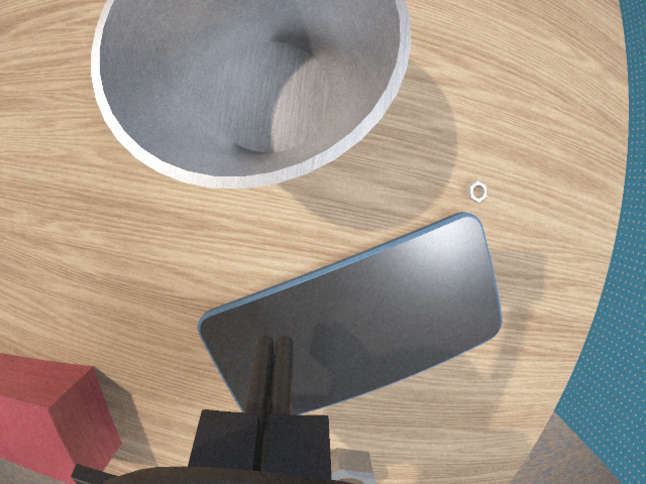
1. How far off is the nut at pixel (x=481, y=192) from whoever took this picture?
The depth is 16.6cm.
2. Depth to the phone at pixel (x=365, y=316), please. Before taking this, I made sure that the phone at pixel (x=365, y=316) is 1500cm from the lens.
It looks closer to 16.8cm, so I'd double-check that 1500cm.
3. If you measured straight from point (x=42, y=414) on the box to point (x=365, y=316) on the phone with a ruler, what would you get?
Estimated: 18.9cm.
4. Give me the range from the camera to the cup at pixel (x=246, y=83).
I'd say 15cm.
